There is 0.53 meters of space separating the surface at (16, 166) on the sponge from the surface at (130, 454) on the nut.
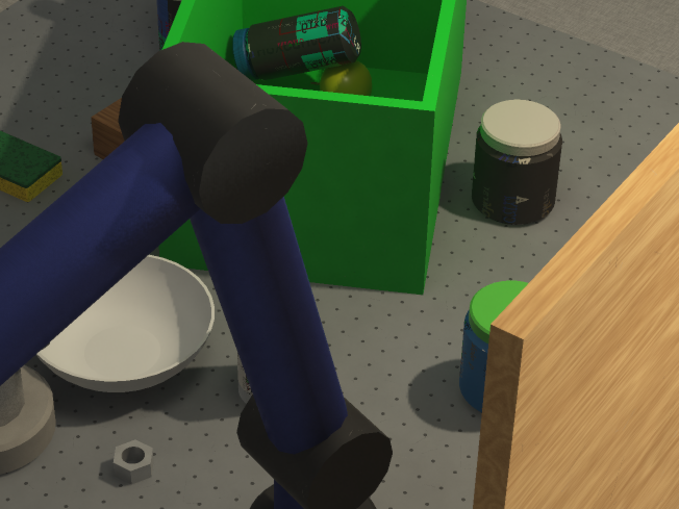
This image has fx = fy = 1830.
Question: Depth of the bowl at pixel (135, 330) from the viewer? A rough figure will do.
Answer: 2.22 meters

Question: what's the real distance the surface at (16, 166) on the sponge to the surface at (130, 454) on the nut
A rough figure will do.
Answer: 0.53 meters

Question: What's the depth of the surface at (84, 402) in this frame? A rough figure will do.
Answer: 2.13 meters

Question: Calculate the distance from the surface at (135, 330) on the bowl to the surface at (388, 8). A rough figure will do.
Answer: 0.65 meters

